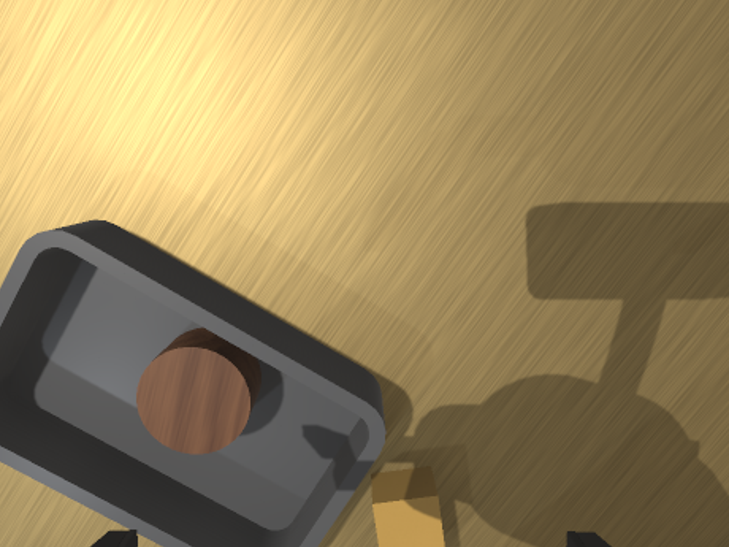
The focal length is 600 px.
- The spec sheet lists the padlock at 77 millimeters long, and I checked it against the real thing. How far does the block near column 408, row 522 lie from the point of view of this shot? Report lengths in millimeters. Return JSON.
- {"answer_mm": 247}
